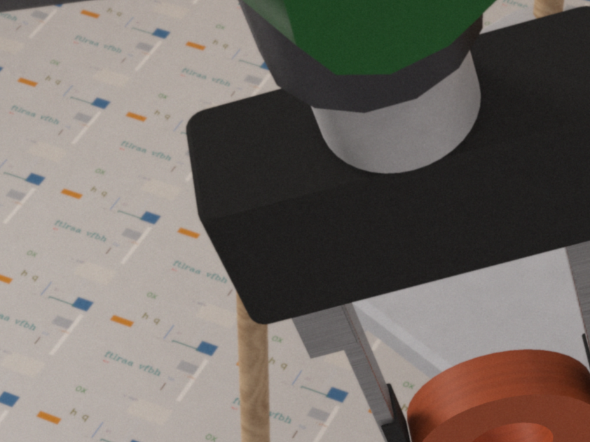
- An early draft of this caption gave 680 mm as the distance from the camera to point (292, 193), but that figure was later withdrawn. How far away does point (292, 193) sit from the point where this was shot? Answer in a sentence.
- Point (292, 193) has a depth from the camera of 565 mm.
